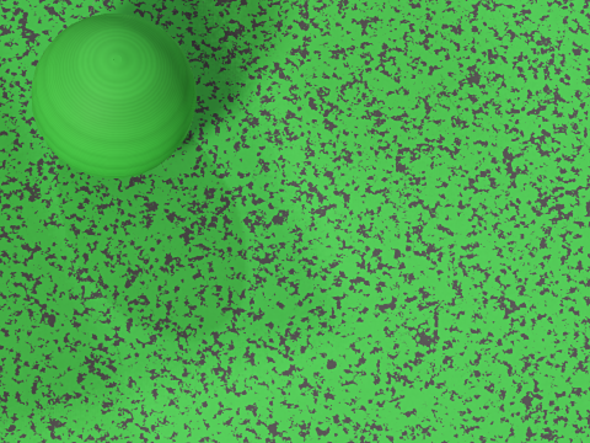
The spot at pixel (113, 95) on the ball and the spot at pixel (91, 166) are 2.1 cm apart.
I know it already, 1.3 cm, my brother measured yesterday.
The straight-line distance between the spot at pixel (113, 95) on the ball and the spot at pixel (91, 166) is 1.3 cm.
